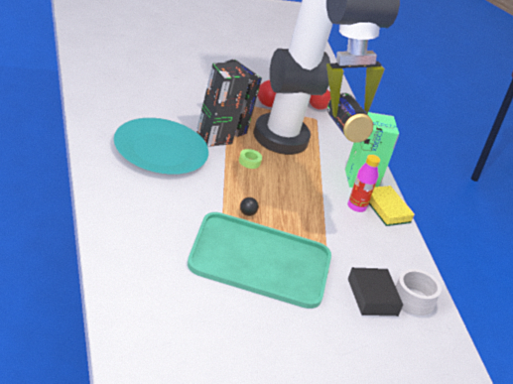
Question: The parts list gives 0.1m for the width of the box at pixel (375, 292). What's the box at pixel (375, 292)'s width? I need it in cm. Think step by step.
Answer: True span ≈ 10.0 cm (from the question)
So the width is 10.0 cm.
